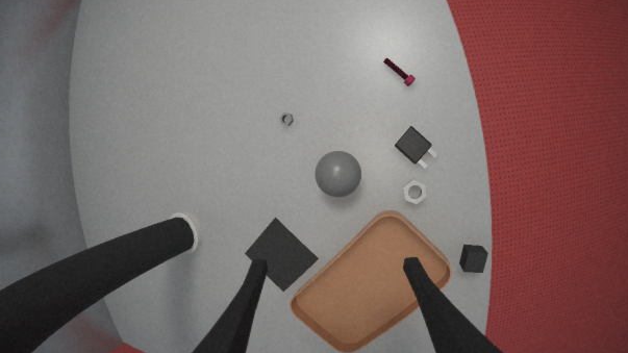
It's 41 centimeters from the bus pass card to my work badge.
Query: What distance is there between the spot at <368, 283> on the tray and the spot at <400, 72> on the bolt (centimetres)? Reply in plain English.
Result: Around 33.9 centimeters.
